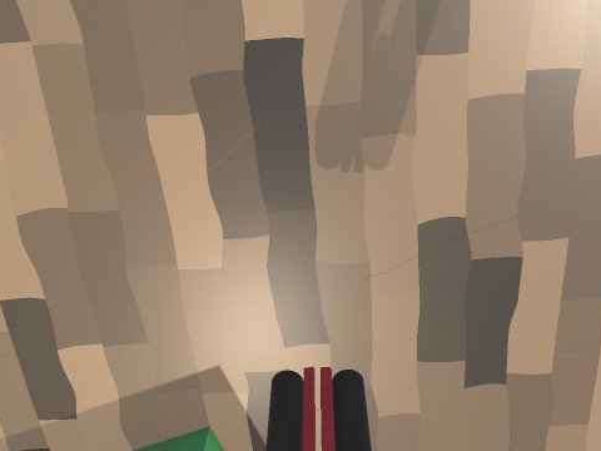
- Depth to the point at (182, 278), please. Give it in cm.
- 12.1 centimetres.
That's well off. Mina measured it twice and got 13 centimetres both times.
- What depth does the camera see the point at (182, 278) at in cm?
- 13 centimetres.
